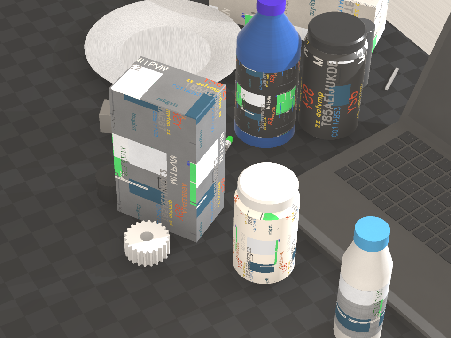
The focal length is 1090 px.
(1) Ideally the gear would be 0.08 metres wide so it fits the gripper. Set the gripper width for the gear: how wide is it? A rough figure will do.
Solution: 0.04 metres
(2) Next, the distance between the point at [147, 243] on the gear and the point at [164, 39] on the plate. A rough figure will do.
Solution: 0.36 metres
